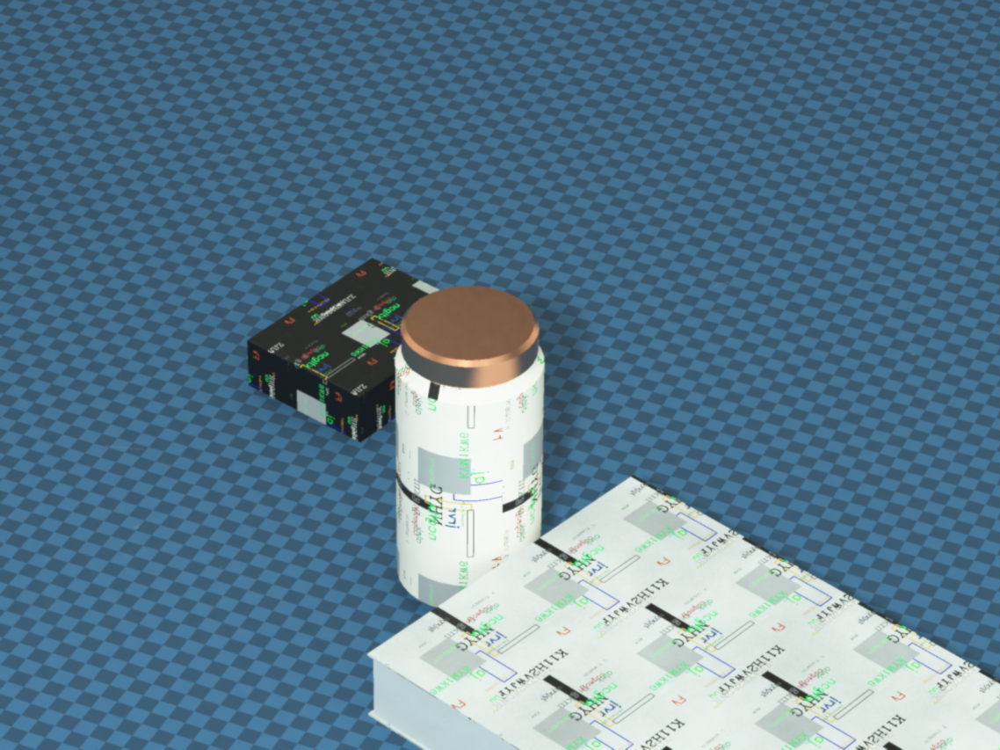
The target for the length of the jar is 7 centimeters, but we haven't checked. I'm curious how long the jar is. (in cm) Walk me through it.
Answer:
Depth ≈ 164.1 cm
Opposite edges: (469, 286), (469, 584)
Size in the image = 584 − 286 = 298 px
Focal length ≈ 3800 px
True size = depth × size in the image / focal length = 164.1 × 298 / 3800 = 12.9 cm
